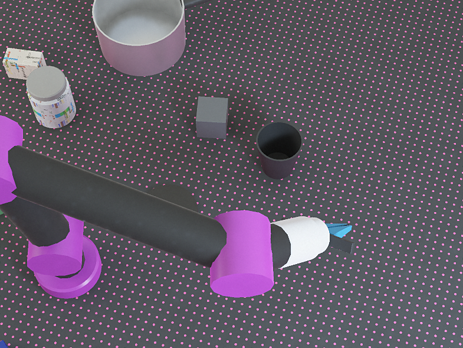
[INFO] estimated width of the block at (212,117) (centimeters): 5
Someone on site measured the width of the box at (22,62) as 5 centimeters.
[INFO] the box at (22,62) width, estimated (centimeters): 5
